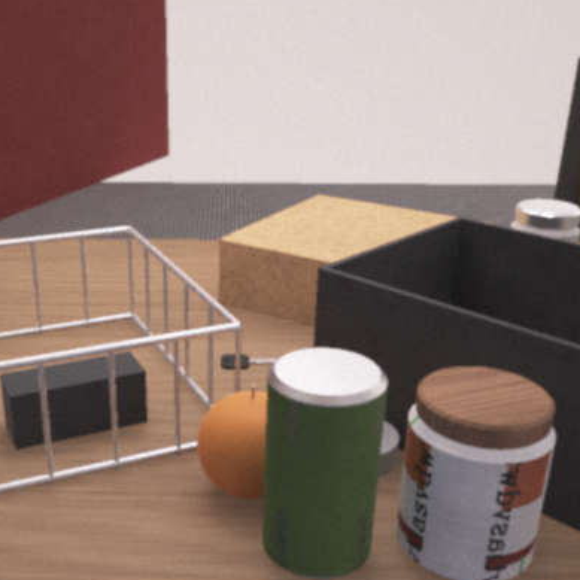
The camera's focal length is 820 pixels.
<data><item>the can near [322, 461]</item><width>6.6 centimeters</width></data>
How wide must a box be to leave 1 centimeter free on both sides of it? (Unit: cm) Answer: 8.6
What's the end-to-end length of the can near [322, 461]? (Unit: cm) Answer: 13.9
